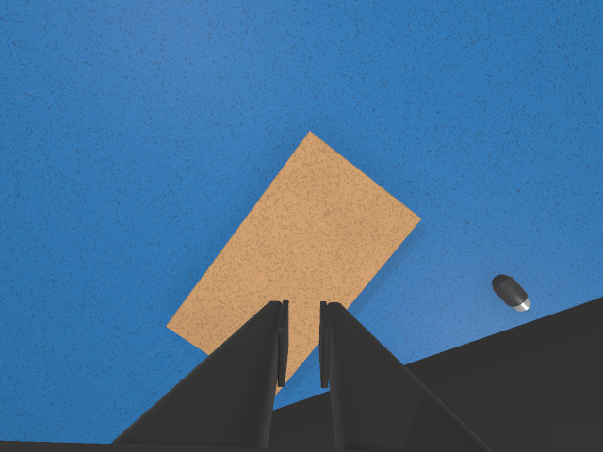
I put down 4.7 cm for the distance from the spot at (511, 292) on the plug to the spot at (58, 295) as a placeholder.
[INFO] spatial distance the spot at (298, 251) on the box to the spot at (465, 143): 20.7 cm
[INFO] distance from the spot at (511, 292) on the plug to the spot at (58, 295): 49.1 cm
